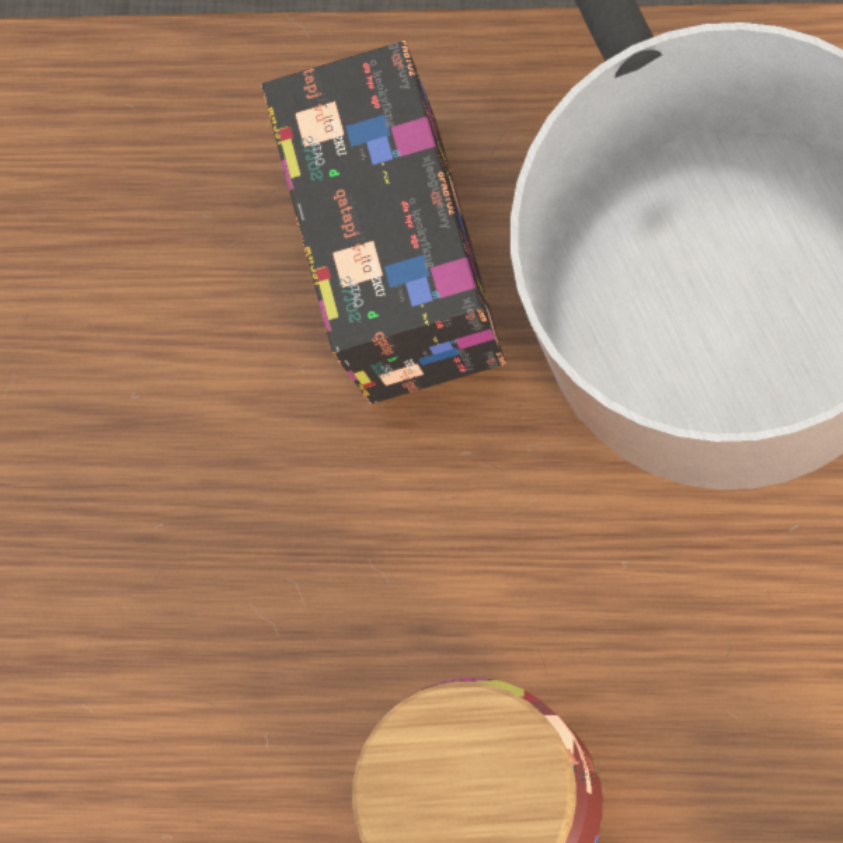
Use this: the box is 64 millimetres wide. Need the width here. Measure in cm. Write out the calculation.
Real size: about 6.4 cm (as stated)
Answer: 6.4 cm
